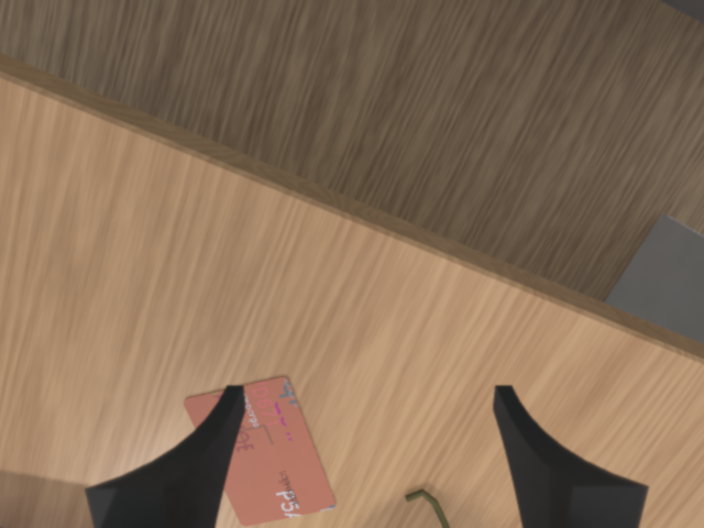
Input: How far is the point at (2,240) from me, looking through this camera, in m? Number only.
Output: 0.239
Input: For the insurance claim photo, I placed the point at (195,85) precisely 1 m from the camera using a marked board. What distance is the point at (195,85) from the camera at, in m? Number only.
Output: 1
